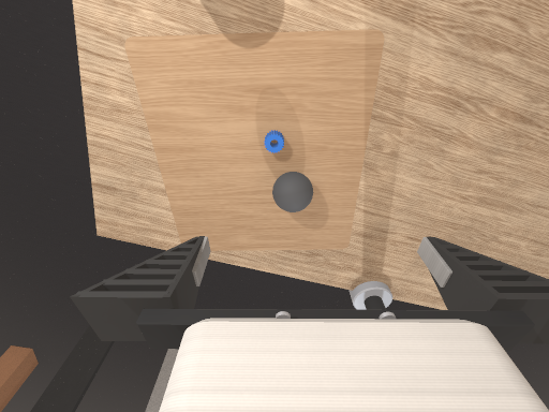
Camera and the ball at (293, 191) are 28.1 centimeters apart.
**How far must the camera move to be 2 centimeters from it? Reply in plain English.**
It works out to 26.1 centimeters.

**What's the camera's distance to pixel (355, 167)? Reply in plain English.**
The camera is 31.5 centimeters from pixel (355, 167).

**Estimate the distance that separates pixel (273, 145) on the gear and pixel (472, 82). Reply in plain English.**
It comes to 22 centimeters.

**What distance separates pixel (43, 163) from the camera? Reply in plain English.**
89.6 centimeters.

